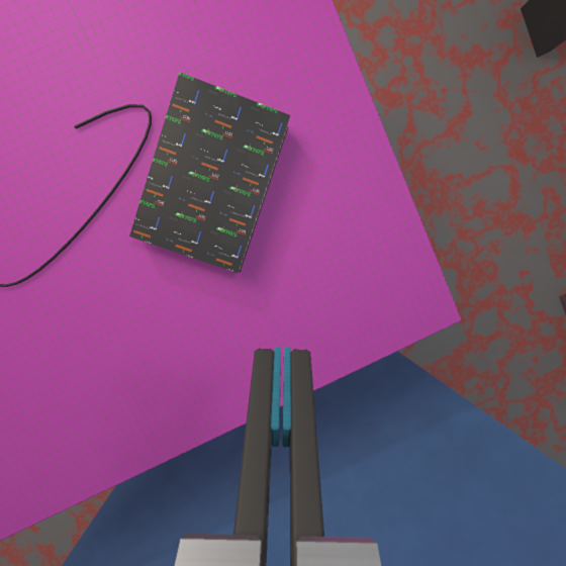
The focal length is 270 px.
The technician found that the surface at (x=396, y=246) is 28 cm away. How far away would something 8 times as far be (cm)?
224 cm

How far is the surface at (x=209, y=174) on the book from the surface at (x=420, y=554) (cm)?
Approx. 39.3 cm

